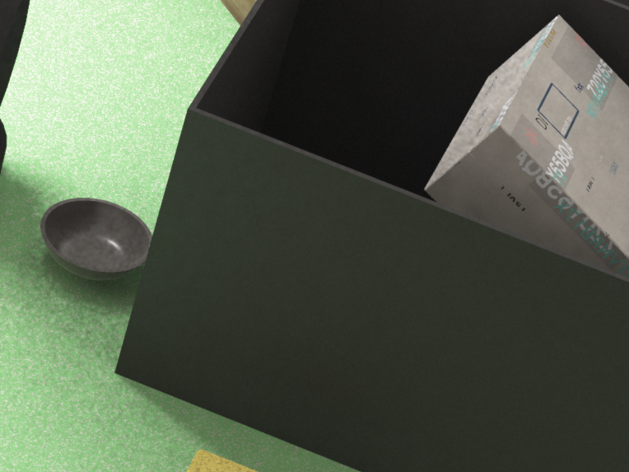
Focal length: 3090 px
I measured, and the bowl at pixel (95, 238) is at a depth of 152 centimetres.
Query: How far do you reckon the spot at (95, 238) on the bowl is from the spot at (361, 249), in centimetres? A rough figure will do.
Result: 20 centimetres.
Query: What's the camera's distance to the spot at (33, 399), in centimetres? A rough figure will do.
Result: 142 centimetres.
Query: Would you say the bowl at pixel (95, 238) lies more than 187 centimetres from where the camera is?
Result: No.
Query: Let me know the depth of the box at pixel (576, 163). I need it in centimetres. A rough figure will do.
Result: 142 centimetres.
